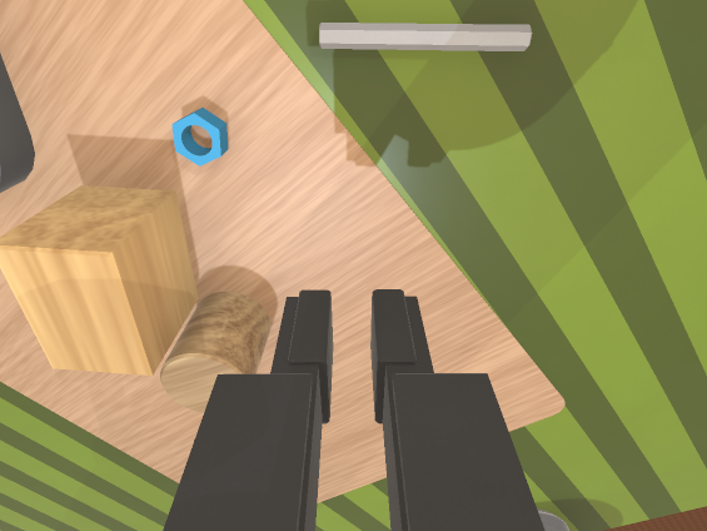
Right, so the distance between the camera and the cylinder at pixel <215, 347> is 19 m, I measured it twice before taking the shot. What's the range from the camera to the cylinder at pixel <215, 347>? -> I think there's been a mix-up: it looks like 18.6cm, not 19 m.
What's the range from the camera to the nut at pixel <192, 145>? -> That's 16.9cm.
